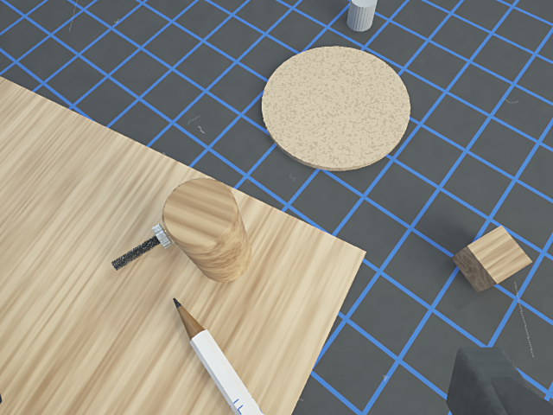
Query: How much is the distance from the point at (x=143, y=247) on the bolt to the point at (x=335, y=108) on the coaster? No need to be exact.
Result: about 14 cm
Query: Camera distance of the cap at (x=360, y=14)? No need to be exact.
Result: about 27 cm
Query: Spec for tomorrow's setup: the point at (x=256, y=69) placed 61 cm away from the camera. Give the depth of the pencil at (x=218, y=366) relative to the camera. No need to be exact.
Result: about 19 cm
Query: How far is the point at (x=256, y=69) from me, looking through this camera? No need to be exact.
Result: about 27 cm
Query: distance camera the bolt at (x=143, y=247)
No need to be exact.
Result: about 21 cm
